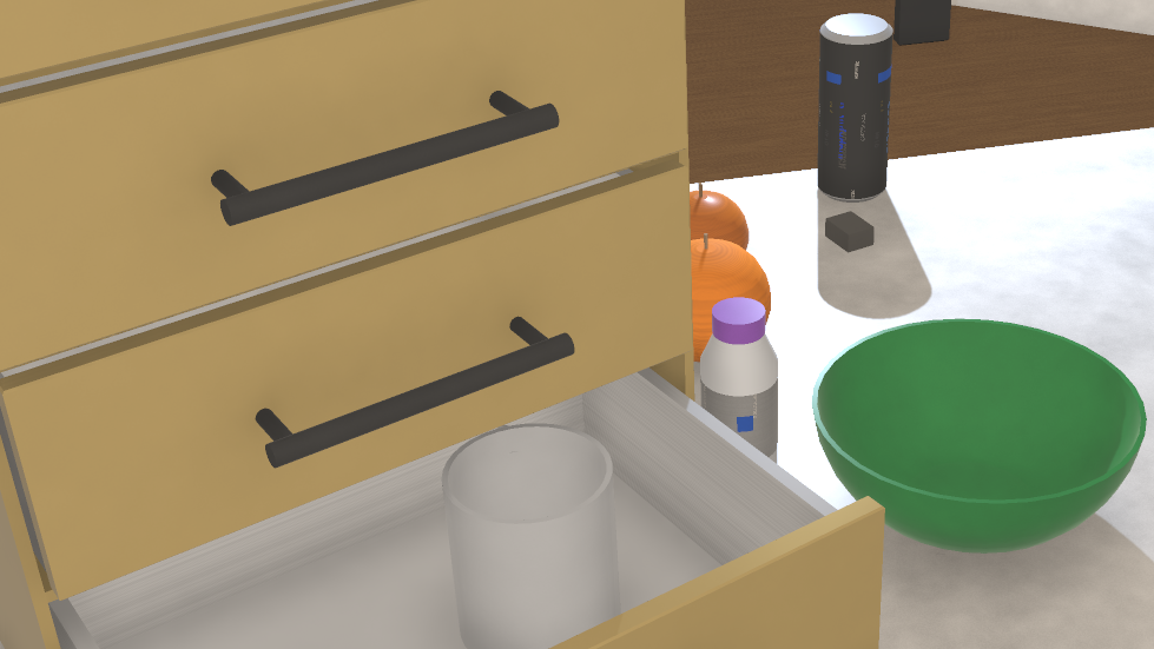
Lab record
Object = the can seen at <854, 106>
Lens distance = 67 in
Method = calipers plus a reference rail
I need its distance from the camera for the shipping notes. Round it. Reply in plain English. 67 in, going by the figure you gave.
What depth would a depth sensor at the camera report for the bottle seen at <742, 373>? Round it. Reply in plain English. 51 in from the camera.
